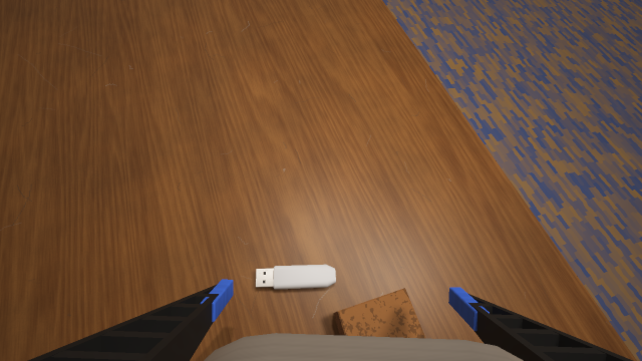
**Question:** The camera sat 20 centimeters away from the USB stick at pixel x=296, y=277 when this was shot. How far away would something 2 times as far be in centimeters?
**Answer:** That comes to 40 centimeters.

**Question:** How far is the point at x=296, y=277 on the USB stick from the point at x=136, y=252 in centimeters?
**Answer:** It comes to 11.3 centimeters.

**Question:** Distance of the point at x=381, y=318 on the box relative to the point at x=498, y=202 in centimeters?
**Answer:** It comes to 14.7 centimeters.

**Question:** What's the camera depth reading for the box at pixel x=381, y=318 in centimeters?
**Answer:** 18 centimeters.

